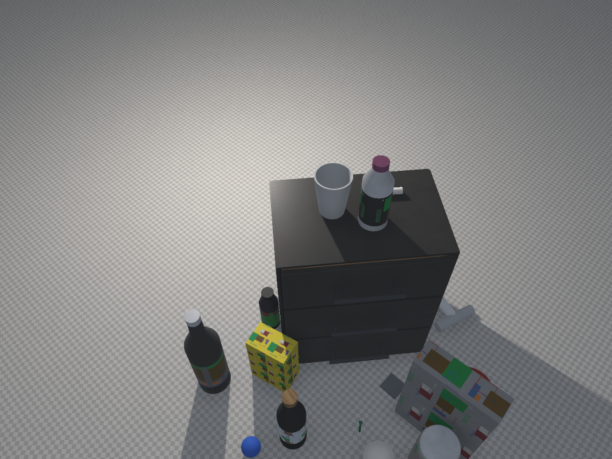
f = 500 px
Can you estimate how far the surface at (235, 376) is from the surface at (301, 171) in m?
~0.716 metres
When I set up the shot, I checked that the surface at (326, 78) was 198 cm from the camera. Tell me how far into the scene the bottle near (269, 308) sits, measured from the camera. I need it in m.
~1.21 metres
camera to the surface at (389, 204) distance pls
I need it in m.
~0.93 metres
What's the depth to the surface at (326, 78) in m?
1.98 metres
